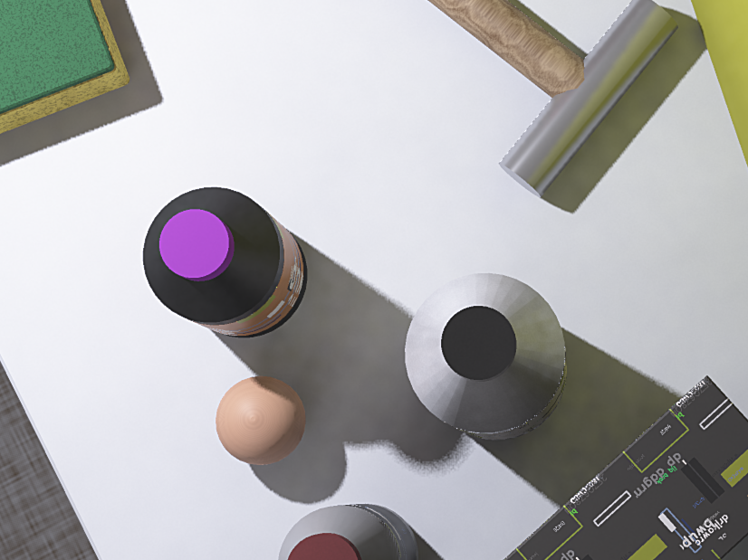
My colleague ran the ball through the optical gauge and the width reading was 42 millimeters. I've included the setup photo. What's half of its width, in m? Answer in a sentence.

That would be 0.021 m.

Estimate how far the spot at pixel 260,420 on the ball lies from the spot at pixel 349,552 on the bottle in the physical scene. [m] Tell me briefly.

Straight line: 0.141 m.

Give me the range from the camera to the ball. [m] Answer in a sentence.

It's 0.895 m away.

